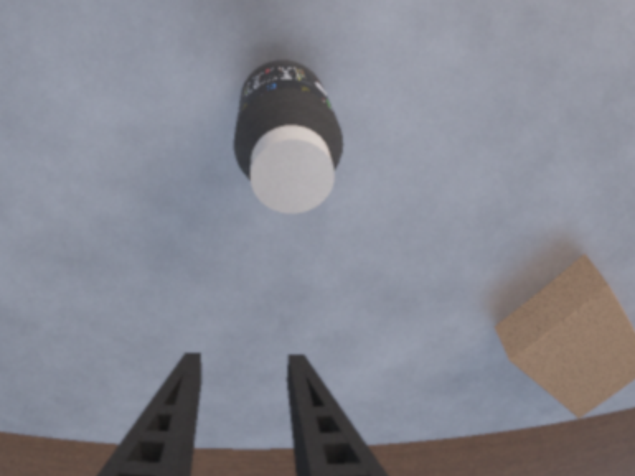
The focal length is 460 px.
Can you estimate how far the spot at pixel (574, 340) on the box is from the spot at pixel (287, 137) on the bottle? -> Approx. 295 mm.
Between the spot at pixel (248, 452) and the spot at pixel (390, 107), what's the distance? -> Approx. 1970 mm.
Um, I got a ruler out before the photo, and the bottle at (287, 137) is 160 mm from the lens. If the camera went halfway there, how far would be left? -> 80 mm.
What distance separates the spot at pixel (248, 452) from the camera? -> Approx. 1944 mm.
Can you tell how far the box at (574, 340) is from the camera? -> Approx. 330 mm.
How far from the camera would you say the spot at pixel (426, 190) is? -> Approx. 287 mm.
